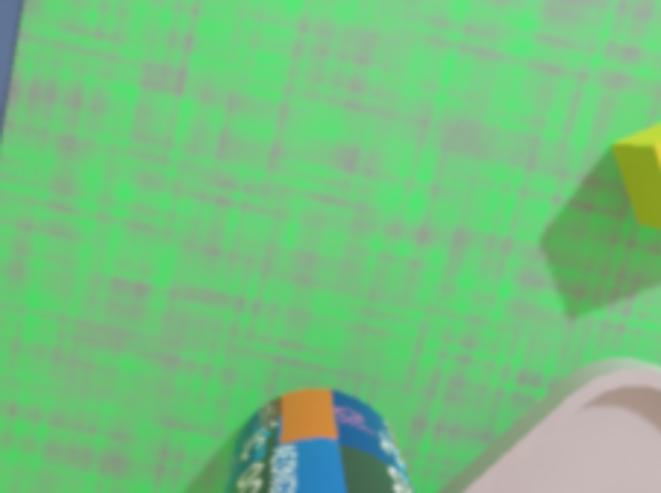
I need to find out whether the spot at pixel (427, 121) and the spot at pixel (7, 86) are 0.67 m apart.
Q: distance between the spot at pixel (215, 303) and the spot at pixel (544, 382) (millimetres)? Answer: 104
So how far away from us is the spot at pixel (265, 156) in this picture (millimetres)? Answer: 217
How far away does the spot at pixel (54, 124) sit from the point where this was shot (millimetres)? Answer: 212
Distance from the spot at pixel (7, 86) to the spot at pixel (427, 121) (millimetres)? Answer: 123
